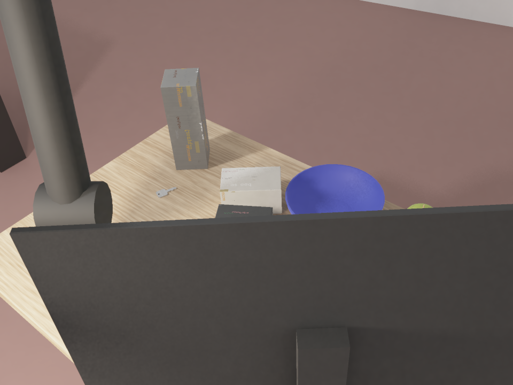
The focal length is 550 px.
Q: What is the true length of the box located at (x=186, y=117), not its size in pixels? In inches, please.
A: 9 inches
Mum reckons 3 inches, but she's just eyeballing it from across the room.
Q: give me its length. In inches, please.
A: 9 inches
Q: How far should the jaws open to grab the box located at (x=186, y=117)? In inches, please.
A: 3 inches
